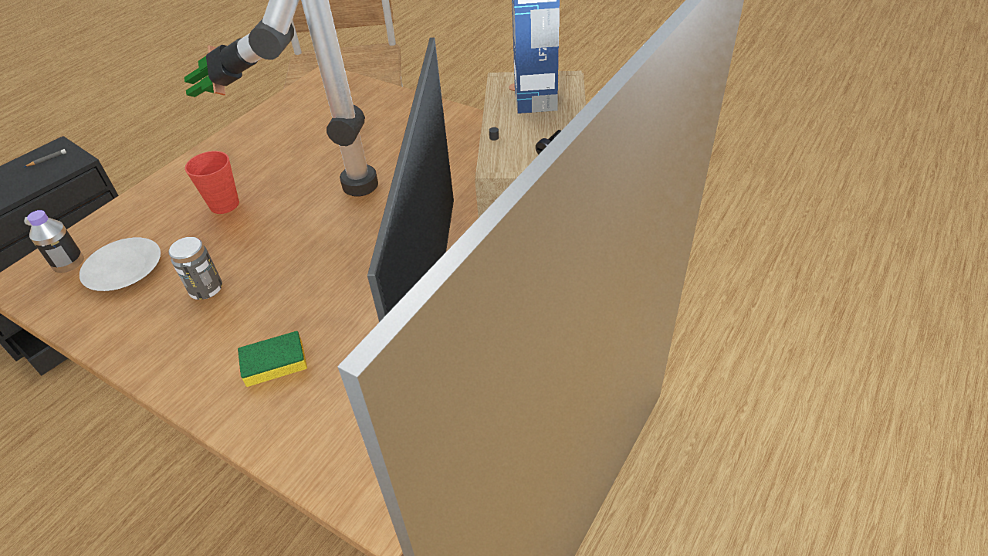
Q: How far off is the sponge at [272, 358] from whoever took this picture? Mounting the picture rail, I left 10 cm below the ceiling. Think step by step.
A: Real size ~ 10.3 cm
Endpoints: (240, 368), (303, 349)
Apparent size = sqrt((303 - 240)**2 + (368 - 349)**2) = 66 px
Focal length ~ 680 px
Depth = focal length * real size / apparent size = 680 * 10.3 / 66 = 106.1 cm
